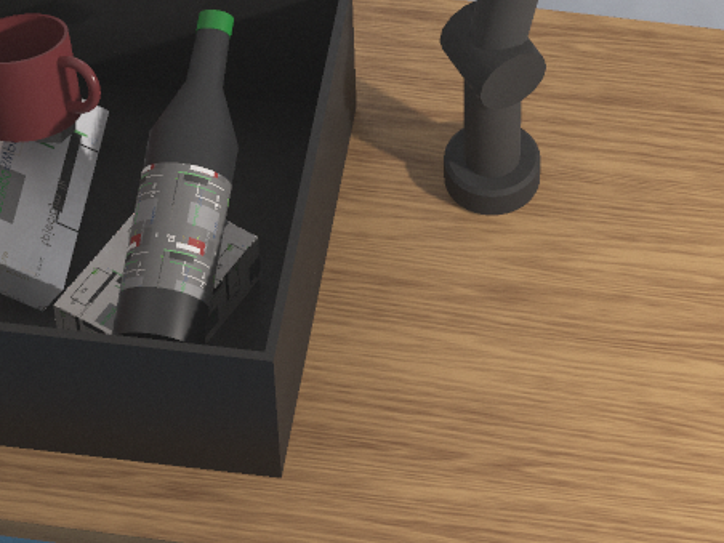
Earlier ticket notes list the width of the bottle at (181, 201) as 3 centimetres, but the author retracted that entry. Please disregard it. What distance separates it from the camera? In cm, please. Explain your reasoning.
Physical size ≈ 7.5 cm
Endpoints: (143, 168), (231, 184)
Size in pixels = √((231 − 143)² + (184 − 168)²) = 89 px
Focal length ≈ 3760 px
Depth = focal length × physical size ÷ size in pixels = 3760 × 7.5 ÷ 89 = 316.9 cm
